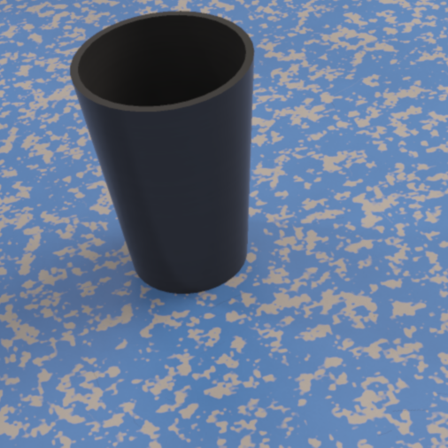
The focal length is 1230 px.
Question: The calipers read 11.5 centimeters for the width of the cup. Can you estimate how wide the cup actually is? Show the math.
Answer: Real span ≈ 11.5 cm, as given
There's nothing to calculate: the width is 11.5 cm.
